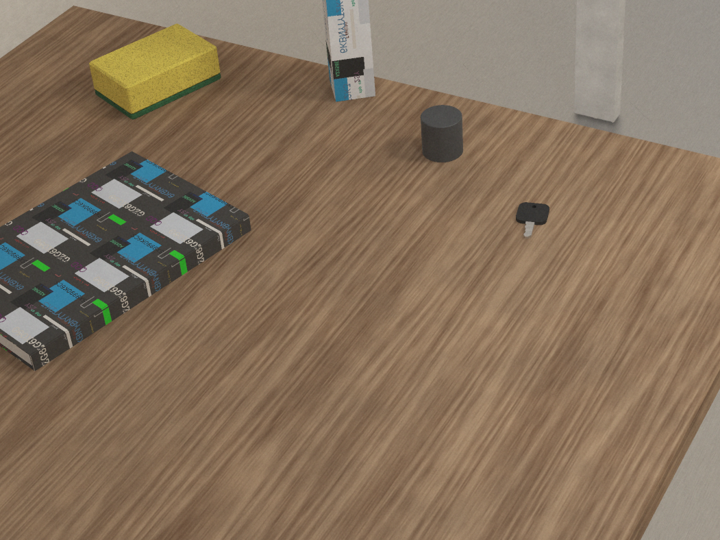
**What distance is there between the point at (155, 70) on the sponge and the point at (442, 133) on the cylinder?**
~31 cm.

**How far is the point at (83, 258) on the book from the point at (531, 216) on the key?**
~39 cm.

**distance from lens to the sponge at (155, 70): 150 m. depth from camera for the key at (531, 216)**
~129 cm.

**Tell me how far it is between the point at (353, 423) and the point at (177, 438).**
~13 cm.

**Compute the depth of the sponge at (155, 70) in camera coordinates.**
About 146 cm, going by the photo. Is 150 m a typo?

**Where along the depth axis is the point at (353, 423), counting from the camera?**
~111 cm.

